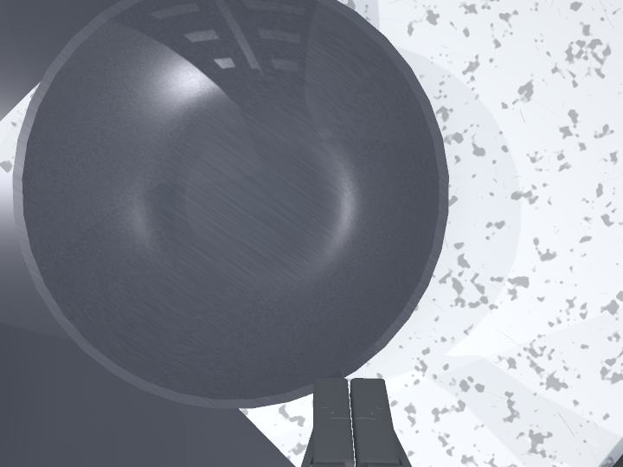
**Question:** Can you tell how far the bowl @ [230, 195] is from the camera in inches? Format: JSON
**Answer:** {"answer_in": 6}

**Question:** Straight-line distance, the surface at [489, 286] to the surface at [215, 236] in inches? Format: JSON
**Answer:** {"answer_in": 5}

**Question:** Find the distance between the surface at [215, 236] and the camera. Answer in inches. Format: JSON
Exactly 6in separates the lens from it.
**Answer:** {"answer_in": 6}

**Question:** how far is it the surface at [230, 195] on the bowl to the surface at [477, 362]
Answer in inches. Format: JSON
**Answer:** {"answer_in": 5}

